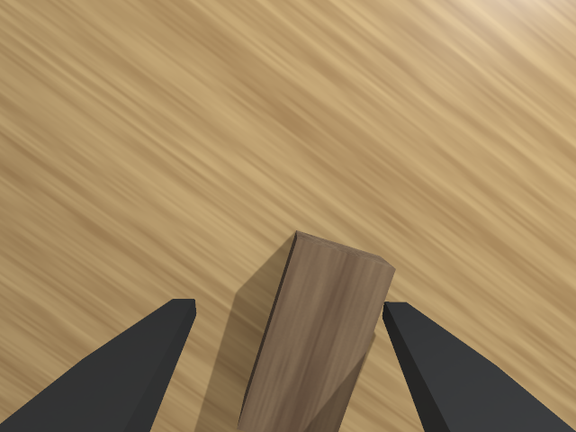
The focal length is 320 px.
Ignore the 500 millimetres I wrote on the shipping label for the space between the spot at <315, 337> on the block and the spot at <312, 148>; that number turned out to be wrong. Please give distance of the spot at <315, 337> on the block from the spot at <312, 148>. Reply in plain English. 66 millimetres or so.
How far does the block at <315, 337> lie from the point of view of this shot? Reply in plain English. Roughly 105 millimetres.
